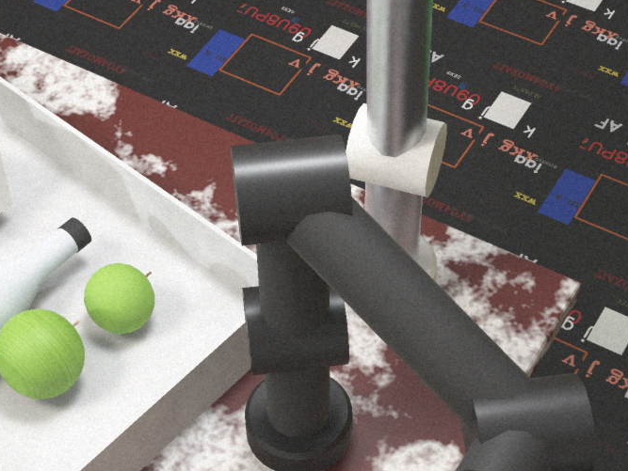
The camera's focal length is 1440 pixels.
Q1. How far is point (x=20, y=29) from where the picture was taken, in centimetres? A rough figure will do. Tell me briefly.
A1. Roughly 252 cm from the viewpoint.

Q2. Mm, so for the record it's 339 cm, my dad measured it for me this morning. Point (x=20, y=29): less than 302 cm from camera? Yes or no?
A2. no

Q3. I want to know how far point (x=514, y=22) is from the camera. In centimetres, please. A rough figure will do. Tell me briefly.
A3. That's 338 cm.

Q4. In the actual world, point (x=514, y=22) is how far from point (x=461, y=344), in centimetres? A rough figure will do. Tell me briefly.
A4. 218 cm

